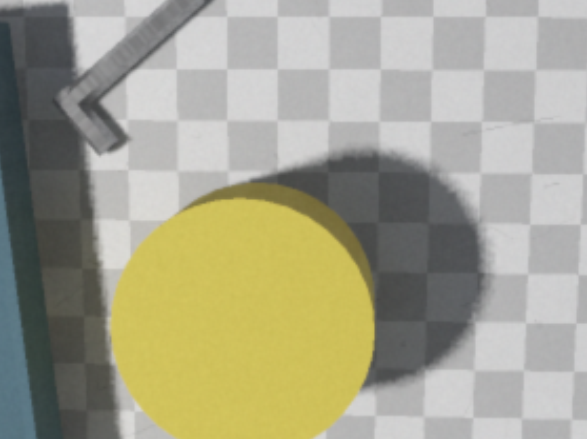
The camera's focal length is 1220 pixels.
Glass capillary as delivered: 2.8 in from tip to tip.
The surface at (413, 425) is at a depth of 12.3 in.
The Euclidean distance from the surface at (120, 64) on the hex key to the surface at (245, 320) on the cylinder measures 2.9 in.
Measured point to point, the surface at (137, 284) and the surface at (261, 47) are 2.8 in apart.
